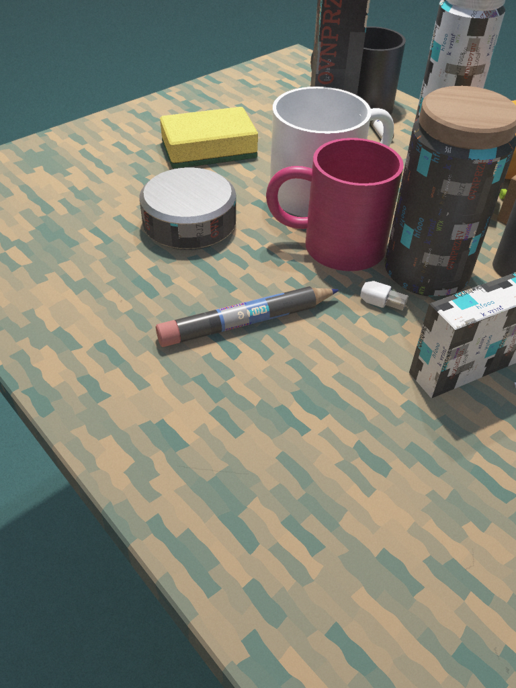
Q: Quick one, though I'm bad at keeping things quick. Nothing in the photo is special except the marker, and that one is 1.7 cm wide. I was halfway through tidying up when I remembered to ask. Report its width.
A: 1.7 cm.
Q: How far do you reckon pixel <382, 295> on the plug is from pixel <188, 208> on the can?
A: 18.1 cm.
